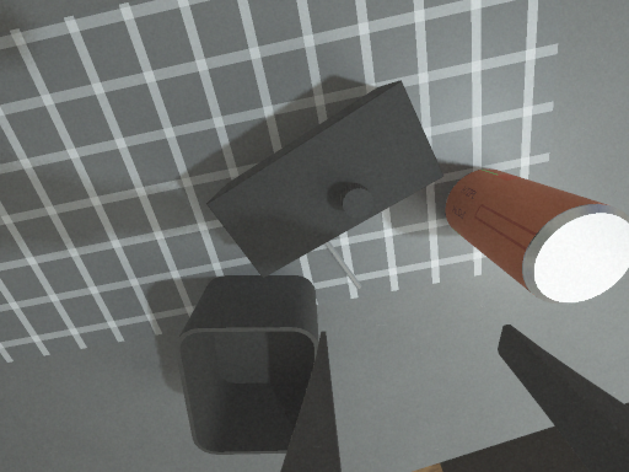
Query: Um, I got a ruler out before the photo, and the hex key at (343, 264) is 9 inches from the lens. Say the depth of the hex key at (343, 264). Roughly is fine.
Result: 9 inches
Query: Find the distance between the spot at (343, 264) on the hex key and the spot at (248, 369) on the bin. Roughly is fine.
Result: 5 inches
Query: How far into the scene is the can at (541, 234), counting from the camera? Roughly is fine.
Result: 5 inches
